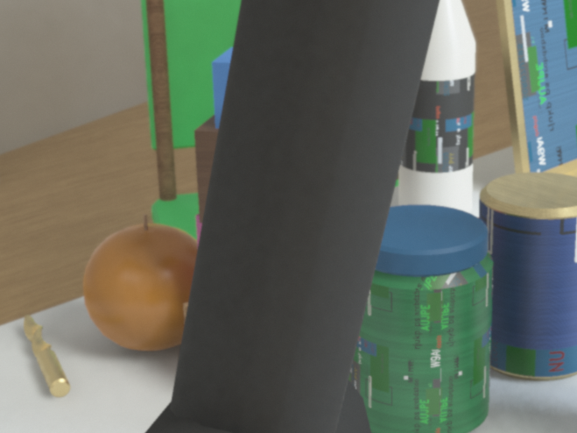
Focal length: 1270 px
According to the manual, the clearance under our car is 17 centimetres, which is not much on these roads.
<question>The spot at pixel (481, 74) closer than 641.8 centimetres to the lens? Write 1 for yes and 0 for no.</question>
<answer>1</answer>
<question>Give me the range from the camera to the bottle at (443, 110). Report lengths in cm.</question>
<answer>98.4 centimetres</answer>
